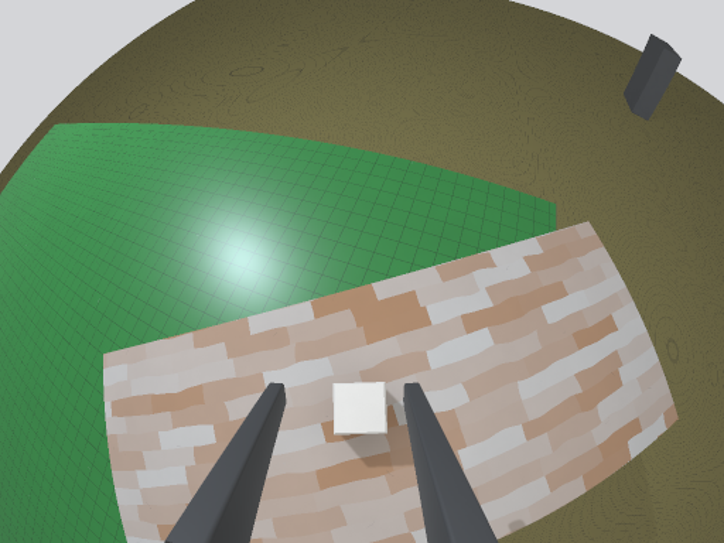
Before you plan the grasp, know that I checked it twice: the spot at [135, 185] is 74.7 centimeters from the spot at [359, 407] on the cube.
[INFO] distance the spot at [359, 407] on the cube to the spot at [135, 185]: 74.7 centimeters
